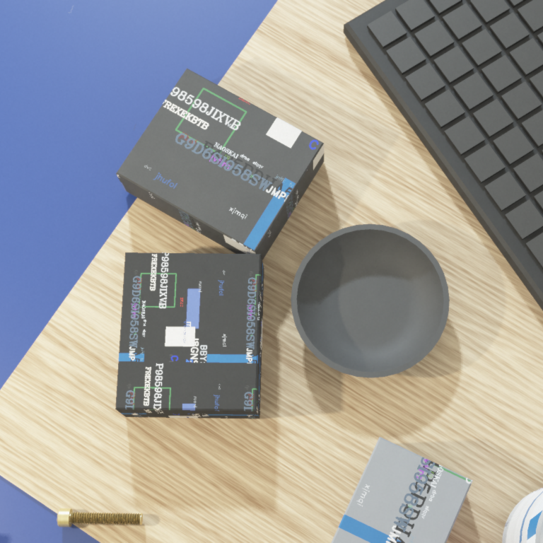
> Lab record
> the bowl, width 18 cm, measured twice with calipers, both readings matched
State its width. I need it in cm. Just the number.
18
